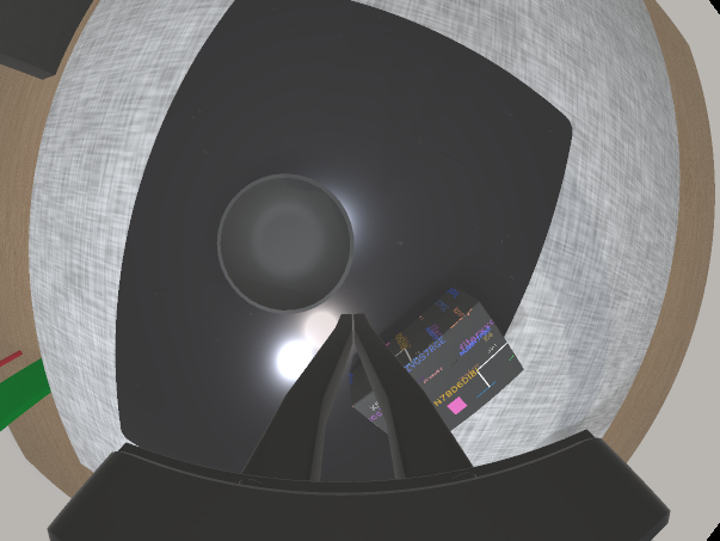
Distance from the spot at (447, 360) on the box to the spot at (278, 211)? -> approximately 6.9 inches
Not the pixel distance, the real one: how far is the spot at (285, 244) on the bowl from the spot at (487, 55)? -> approximately 10.9 inches
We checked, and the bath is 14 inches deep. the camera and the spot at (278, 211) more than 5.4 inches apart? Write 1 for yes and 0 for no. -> 1
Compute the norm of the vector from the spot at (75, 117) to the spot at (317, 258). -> approximately 14.3 inches
